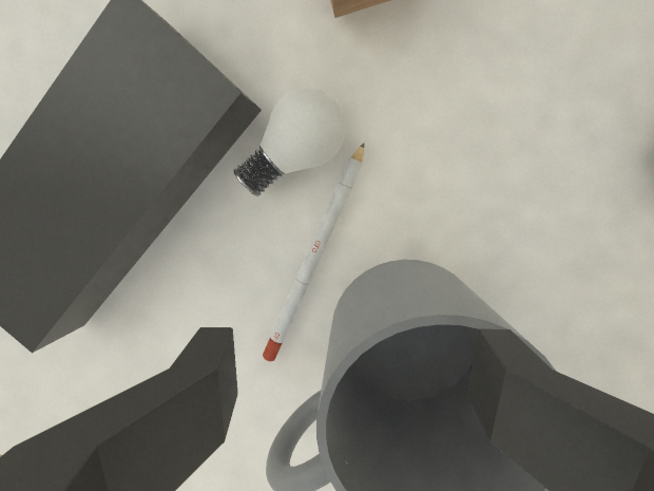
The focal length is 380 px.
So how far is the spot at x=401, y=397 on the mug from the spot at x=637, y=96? approximately 18.1cm
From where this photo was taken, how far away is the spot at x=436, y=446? approximately 16.5cm
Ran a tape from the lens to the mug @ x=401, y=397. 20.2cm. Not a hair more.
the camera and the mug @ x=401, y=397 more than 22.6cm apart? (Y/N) N
